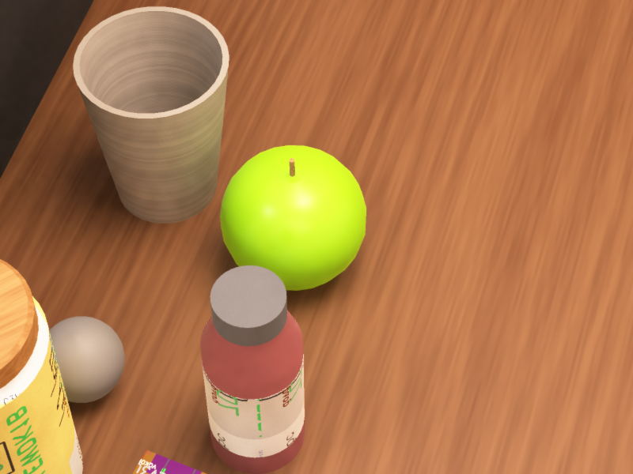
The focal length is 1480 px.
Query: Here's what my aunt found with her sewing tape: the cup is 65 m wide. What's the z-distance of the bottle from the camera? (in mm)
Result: Approx. 591 millimeters
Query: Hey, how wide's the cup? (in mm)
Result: Roughly 65 millimeters. The 65 m figure must have the wrong number or unit.
